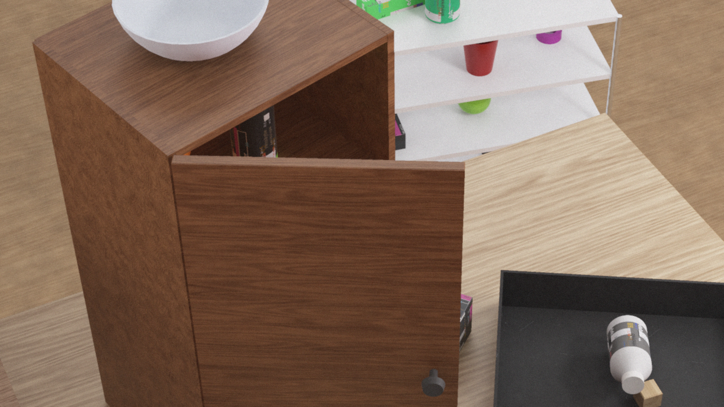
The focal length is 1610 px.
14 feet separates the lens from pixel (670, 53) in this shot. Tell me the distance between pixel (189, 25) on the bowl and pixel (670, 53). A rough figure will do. Around 8 feet.
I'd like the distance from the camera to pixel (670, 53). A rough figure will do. 14 feet.
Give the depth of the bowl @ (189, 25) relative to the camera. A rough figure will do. Around 6 feet.
